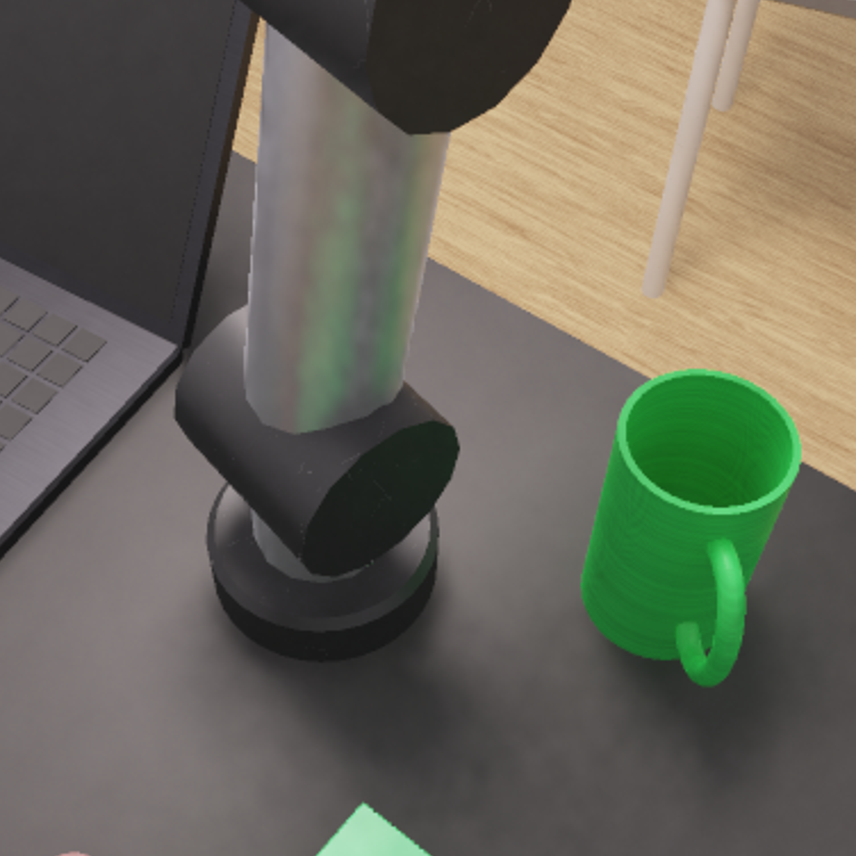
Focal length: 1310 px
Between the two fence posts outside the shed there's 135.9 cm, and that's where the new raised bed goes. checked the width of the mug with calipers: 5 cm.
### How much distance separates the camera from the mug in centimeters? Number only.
37.9

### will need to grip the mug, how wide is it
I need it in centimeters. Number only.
5

